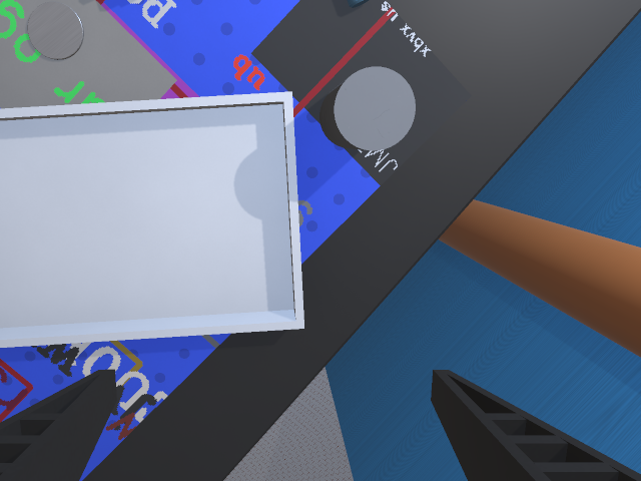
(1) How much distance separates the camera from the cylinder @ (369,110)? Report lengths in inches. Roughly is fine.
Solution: 8
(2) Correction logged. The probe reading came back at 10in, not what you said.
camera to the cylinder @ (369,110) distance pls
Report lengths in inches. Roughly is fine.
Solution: 10
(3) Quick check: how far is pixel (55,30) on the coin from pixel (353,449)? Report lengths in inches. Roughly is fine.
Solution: 32
